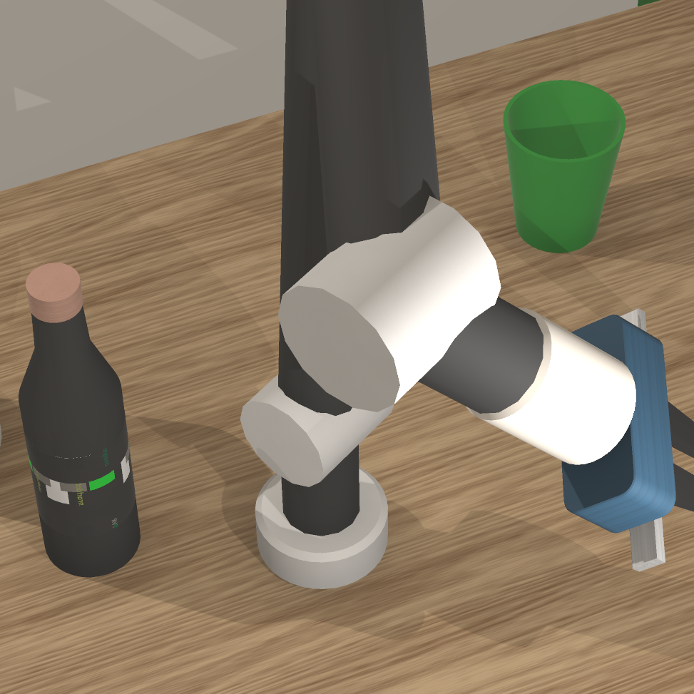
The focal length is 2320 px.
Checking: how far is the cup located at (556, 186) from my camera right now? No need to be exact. 156 centimetres
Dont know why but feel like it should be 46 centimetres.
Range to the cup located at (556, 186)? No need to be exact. 156 centimetres
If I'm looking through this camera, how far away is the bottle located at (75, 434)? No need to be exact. 133 centimetres
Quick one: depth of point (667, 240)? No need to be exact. 162 centimetres
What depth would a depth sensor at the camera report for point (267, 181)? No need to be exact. 167 centimetres
